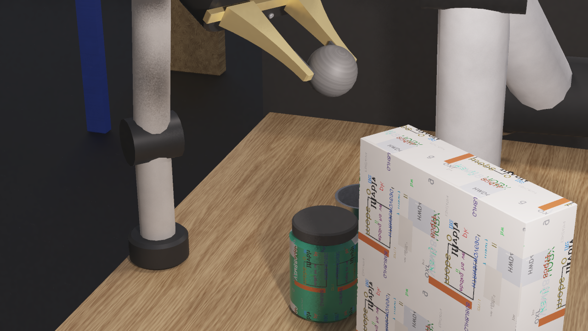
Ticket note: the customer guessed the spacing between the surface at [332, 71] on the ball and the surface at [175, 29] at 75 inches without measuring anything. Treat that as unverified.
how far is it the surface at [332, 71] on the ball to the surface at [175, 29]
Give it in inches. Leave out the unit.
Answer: 120
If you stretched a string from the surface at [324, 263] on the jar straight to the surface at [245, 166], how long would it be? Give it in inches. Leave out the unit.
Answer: 18
